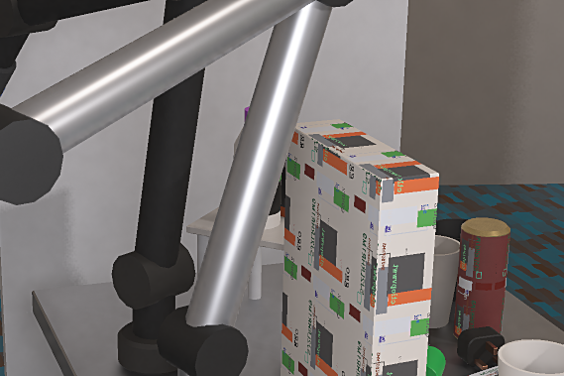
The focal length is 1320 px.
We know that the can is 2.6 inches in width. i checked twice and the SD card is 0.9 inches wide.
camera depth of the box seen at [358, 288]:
57.8 inches
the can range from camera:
70.6 inches
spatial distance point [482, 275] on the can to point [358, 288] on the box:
14.7 inches
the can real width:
2.6 inches
